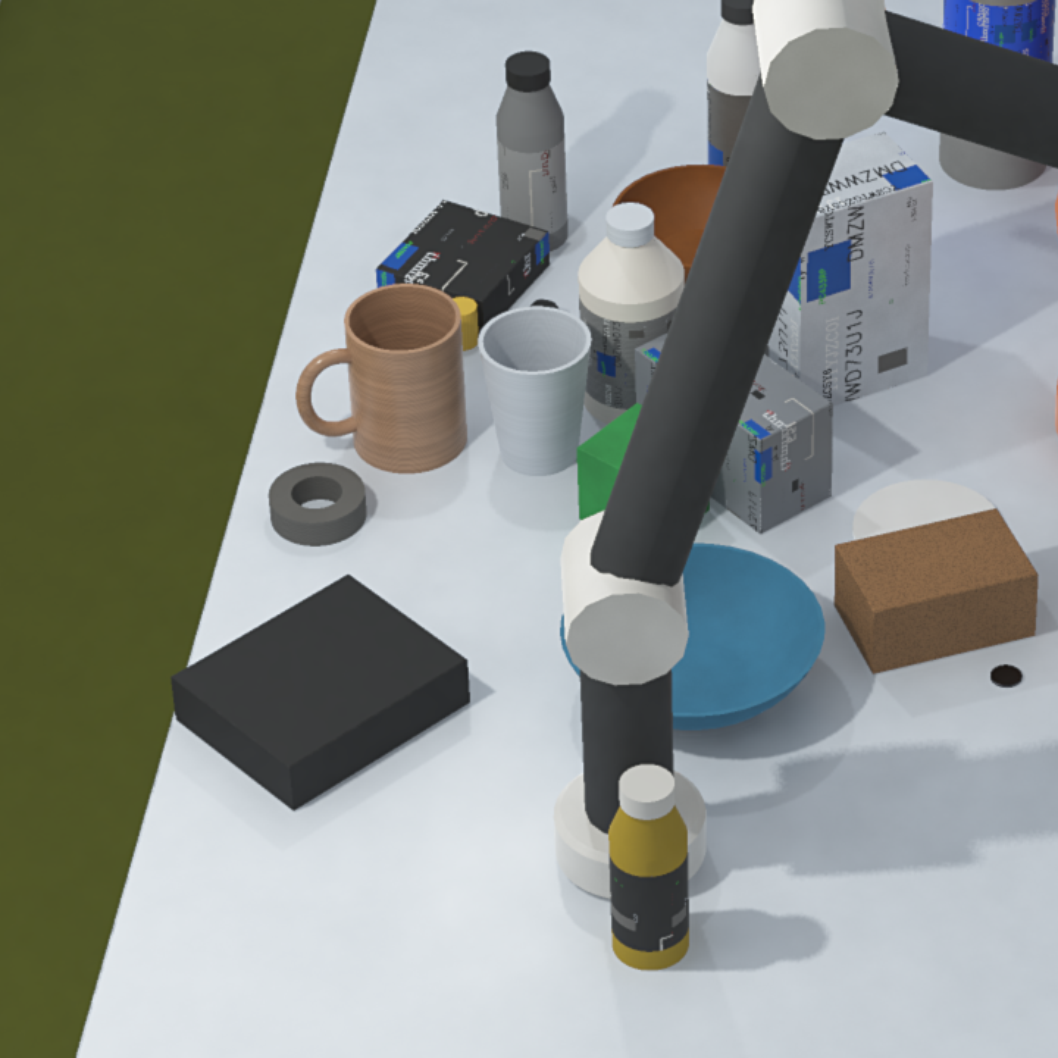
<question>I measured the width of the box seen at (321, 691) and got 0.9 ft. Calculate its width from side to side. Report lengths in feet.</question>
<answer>0.9 ft</answer>
